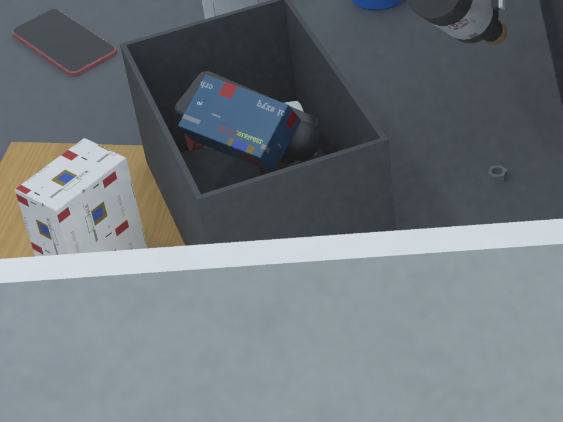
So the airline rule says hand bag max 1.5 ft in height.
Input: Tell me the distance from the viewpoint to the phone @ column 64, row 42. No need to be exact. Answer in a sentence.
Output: That's 6 ft.
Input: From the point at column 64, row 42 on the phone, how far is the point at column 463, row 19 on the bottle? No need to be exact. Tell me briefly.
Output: Roughly 2 ft.
